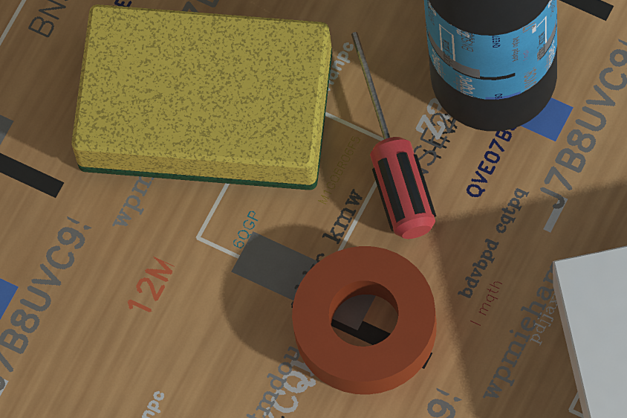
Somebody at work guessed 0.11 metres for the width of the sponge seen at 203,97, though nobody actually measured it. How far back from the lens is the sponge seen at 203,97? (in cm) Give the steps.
True span ~ 7.8 cm
Edges: (195, 180), (208, 13)
Span in the image = sqrt((208 - 195)**2 + (180 - 13)**2) = 168 px
Focal length ~ 4220 px
Depth = focal length * true span / span in the image = 4220 * 7.8 / 168 = 195.9 cm
